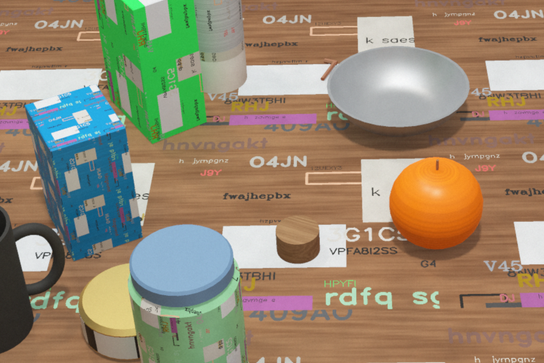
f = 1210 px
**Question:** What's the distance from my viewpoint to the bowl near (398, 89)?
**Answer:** Roughly 125.3 centimetres

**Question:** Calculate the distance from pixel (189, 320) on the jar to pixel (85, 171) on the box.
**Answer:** Roughly 23.4 centimetres

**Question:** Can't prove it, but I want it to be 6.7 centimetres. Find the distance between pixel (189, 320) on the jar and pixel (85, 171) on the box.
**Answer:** Roughly 23.4 centimetres

